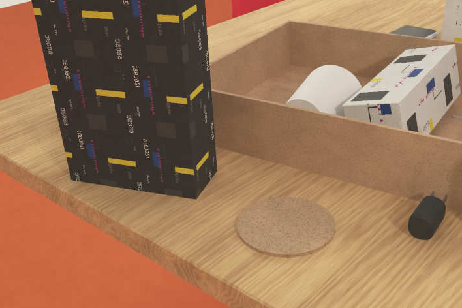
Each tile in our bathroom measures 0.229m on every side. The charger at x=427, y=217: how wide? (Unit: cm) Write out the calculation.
Depth ≈ 53.8 cm
Endpoints: (416, 207), (441, 222)
Span in the image = √((441 - 416)² + (222 - 207)²) = 29 px
Focal length ≈ 580 px
Real span = depth · span in the image / focal length = 53.8 · 29 / 580 = 2.7 cm
